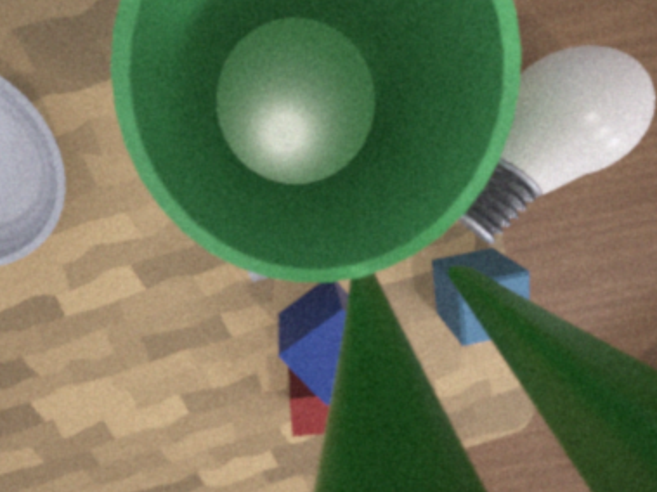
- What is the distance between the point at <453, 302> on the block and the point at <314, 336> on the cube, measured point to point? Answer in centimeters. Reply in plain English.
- It comes to 6.3 cm.
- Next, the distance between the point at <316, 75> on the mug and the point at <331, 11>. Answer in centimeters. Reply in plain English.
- Looks like 2.7 cm.
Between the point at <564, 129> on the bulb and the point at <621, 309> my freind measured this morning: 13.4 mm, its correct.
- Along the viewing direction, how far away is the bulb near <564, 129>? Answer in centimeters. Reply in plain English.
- I'd say 12.8 cm.
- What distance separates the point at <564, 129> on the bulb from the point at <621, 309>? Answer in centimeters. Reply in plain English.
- I think there's been a mix-up: it looks like 13.4 cm, not 13.4 mm.
